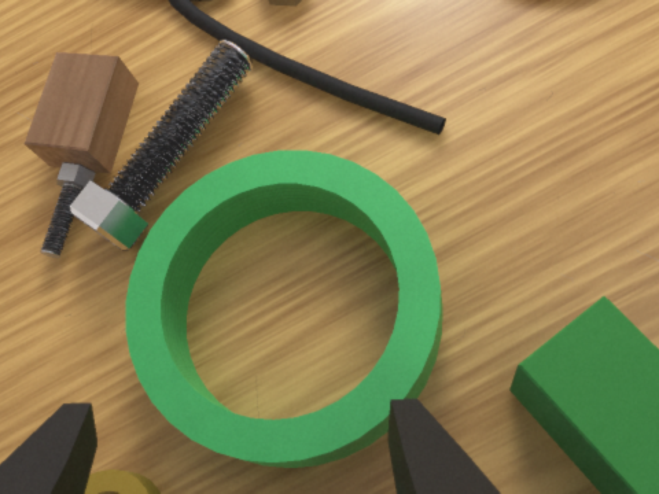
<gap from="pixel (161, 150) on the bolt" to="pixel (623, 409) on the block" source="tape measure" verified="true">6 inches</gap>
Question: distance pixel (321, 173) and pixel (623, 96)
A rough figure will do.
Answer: 4 inches

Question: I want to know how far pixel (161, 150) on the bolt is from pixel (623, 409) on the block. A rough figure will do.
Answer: 6 inches

